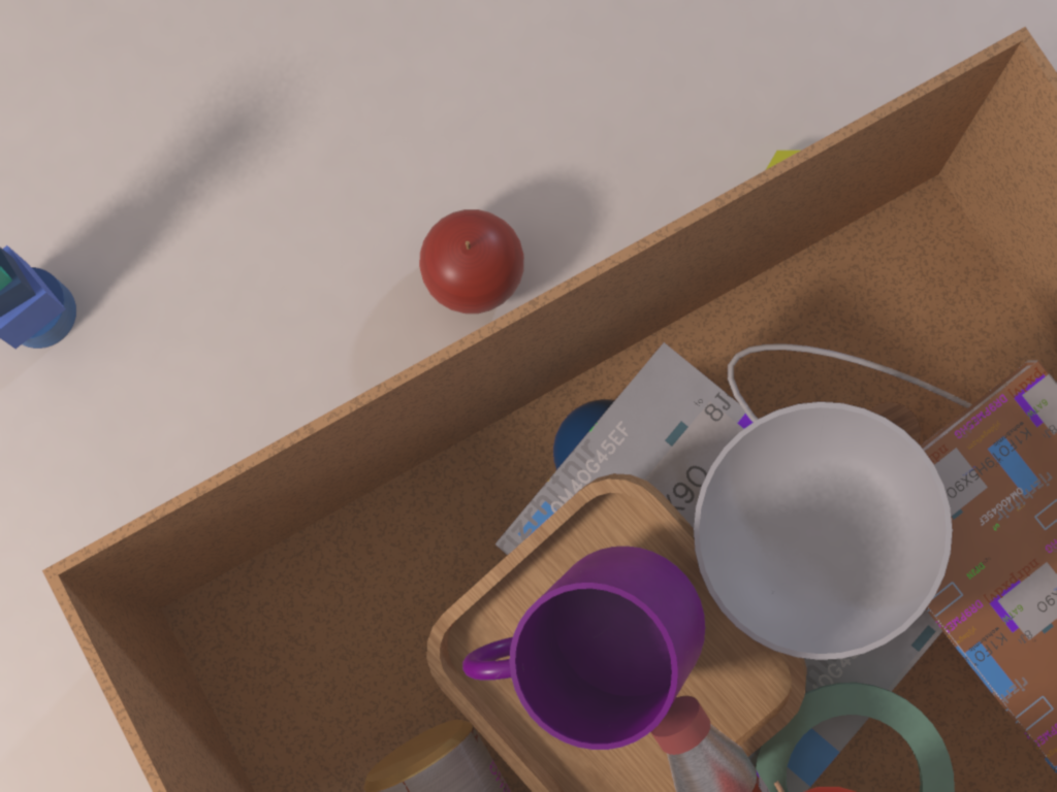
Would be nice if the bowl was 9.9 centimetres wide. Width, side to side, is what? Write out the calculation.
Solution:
Depth ~ 90.6 cm
Opposite edges: (731, 440), (912, 621)
Span in the image = sqrt((912 - 731)**2 + (621 - 440)**2) = 256 px
Focal length ~ 1680 px
Real span = depth * span in the image / focal length = 90.6 * 256 / 1680 = 13.8 cm
